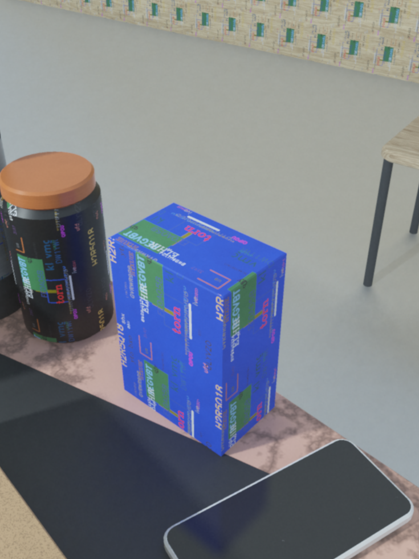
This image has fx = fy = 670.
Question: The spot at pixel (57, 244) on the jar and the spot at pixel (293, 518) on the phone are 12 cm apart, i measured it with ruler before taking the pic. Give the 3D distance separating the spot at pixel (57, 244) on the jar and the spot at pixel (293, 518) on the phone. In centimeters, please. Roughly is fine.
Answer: 12 cm.

